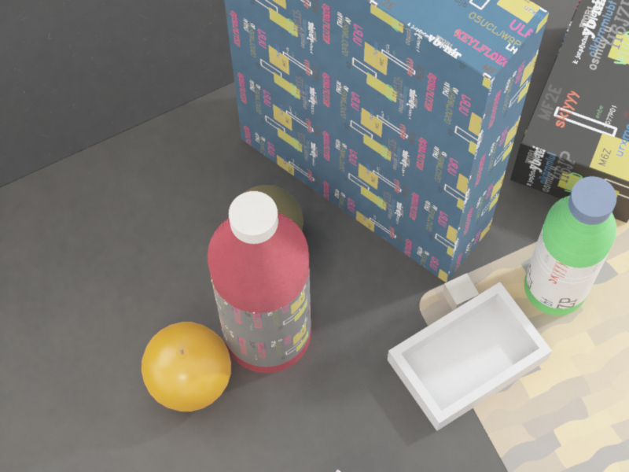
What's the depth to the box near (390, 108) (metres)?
0.847
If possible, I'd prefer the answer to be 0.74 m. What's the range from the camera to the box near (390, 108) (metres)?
0.847
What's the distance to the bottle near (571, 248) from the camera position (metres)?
0.897
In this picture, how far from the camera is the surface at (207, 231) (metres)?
1.034
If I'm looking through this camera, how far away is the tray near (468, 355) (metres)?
0.986
